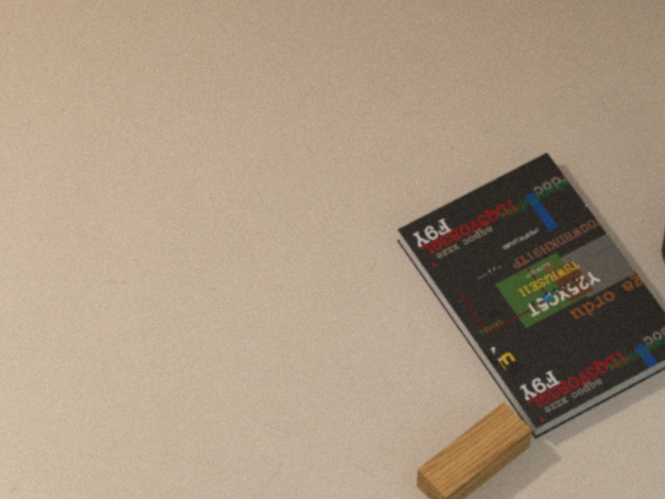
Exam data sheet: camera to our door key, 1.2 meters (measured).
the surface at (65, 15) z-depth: 2.8 meters
